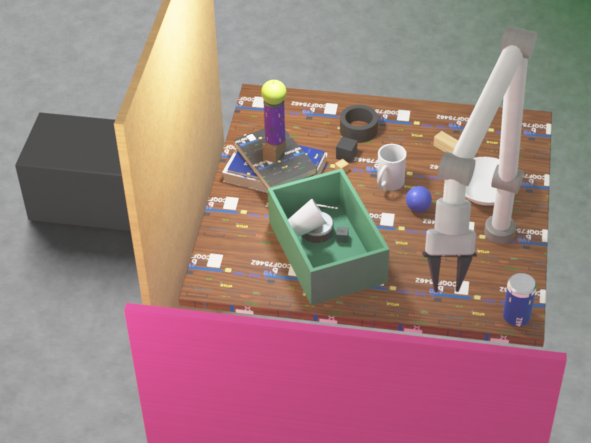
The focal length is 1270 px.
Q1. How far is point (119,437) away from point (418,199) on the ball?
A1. About 1.18 meters

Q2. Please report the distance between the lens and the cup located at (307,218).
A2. About 3.09 meters

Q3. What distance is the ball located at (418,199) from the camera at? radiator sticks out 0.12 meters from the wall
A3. About 3.22 meters

